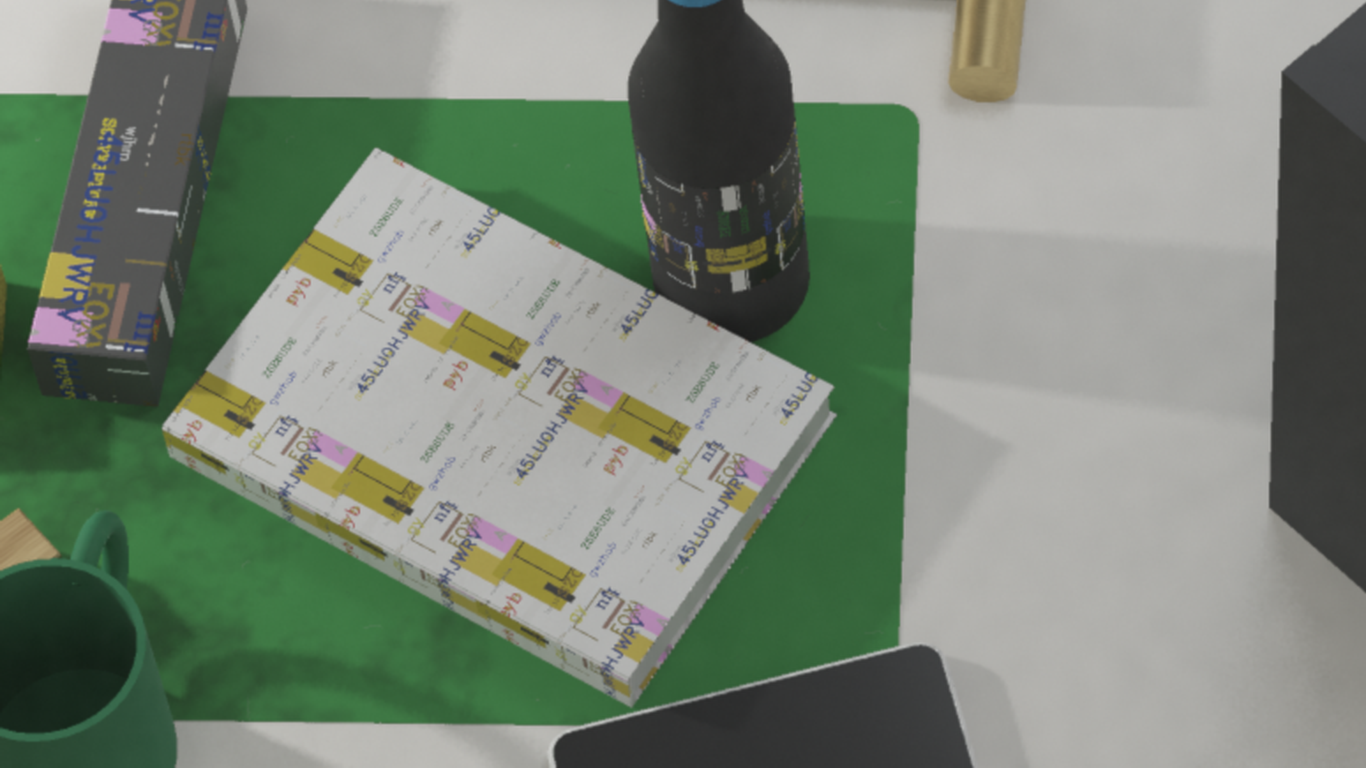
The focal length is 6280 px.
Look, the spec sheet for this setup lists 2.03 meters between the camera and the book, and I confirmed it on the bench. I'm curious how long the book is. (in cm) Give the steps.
Distance from the camera ≈ 203.0 cm, as given
Edges: (266, 293), (740, 551)
Size in pixels = √((740 - 266)² + (551 - 293)²) = 540 px
Actual size = distance from the camera × size in pixels / focal length = 203.0 × 540 / 6280 = 17.5 cm
